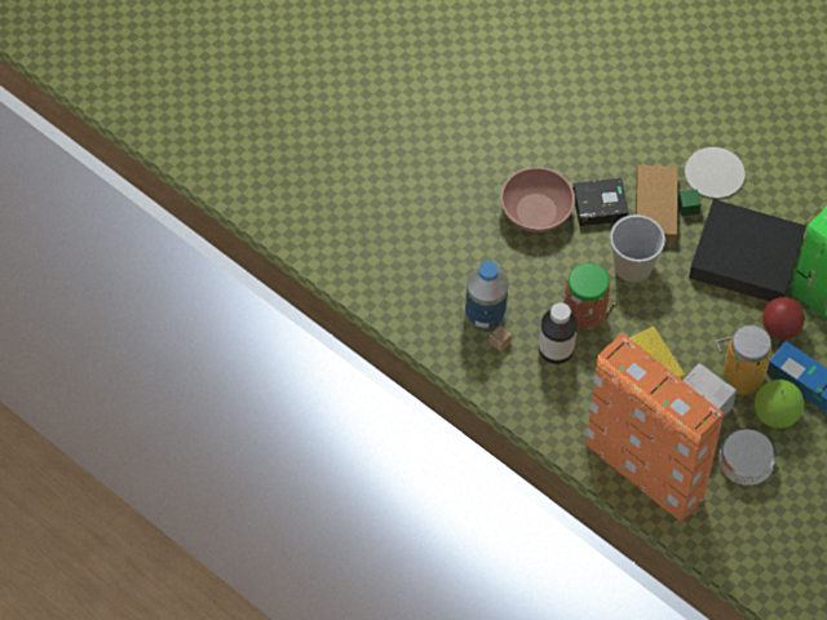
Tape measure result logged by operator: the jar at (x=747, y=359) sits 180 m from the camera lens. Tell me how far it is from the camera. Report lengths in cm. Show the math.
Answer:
180 m can't be right, so I'll go by the picture.
Real size ~ 6.1 cm
Opposite edges: (728, 355), (767, 364)
Apparent size = sqrt((767 - 728)**2 + (364 - 355)**2) = 40 px
Focal length ~ 2830 px
Depth = focal length * real size / apparent size = 2830 * 6.1 / 40 = 431.6 cm
